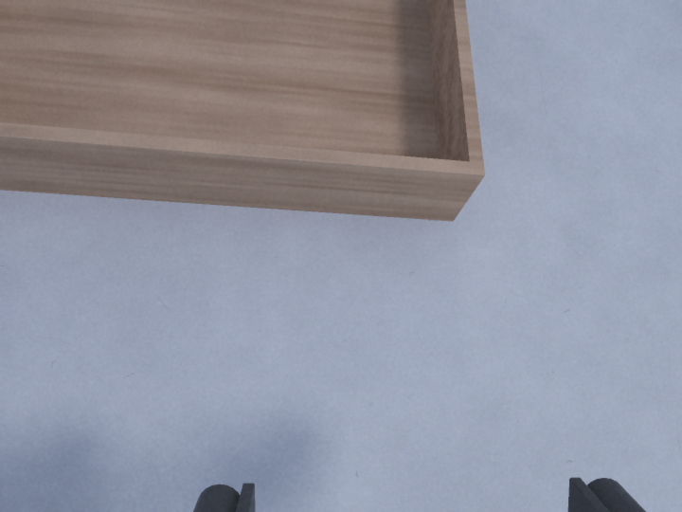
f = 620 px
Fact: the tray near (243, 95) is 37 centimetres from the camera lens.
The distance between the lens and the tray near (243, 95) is 37 centimetres.
